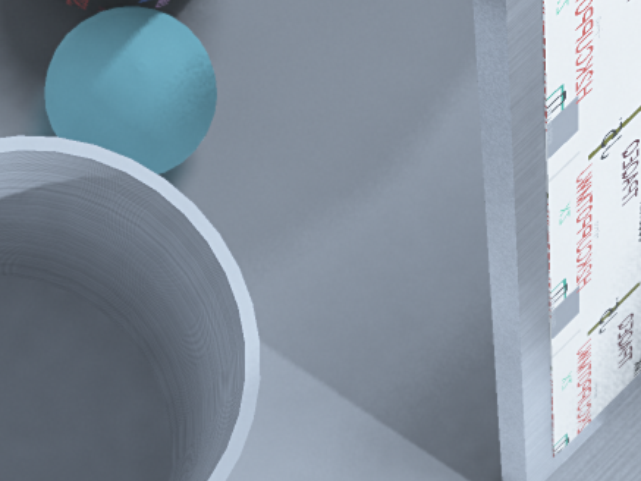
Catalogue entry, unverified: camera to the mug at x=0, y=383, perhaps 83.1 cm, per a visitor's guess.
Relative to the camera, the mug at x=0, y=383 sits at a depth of 64.3 cm.
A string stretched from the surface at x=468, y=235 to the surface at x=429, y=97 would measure 3.6 cm.
